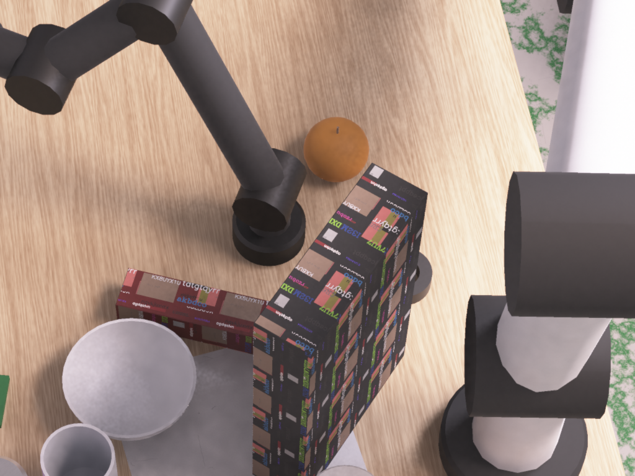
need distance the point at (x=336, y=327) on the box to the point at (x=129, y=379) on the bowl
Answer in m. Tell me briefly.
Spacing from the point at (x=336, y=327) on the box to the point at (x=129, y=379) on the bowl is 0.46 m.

I'll go with the given 0.46 m.

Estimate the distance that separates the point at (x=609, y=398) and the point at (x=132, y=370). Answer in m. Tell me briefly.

It comes to 1.47 m.

